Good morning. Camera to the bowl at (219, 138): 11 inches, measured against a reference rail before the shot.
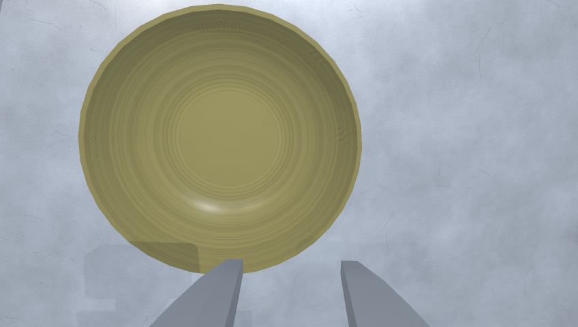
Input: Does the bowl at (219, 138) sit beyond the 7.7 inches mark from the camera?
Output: Yes
